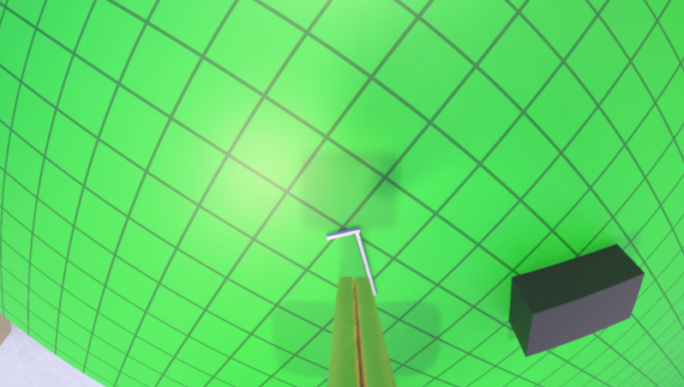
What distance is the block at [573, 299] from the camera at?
approximately 21.7 centimeters

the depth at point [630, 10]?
approximately 16.8 centimeters

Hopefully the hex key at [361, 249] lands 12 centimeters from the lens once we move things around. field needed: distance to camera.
approximately 24 centimeters

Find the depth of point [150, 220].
approximately 23.5 centimeters

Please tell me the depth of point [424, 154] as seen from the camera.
approximately 21.6 centimeters

